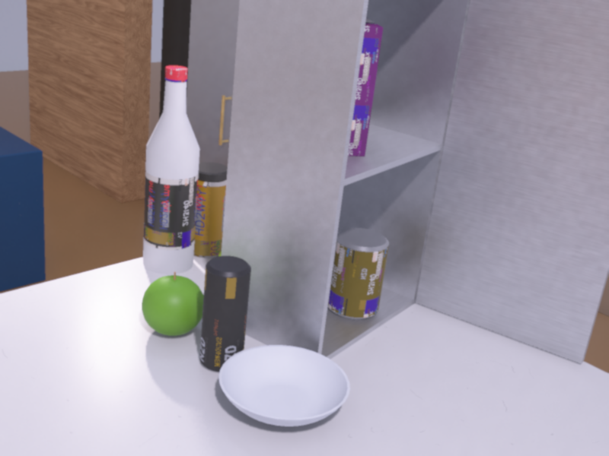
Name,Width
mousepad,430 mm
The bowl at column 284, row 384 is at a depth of 917 mm.
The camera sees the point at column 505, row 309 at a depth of 1078 mm.
